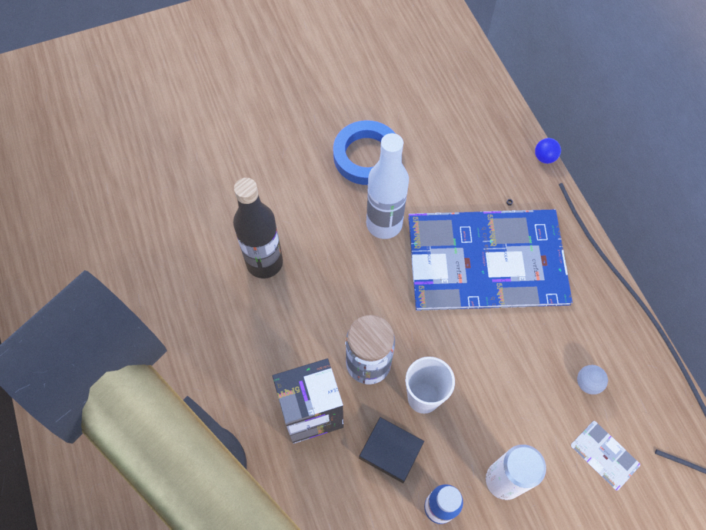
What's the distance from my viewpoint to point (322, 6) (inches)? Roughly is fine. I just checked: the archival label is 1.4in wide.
54
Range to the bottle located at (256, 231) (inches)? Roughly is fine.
39
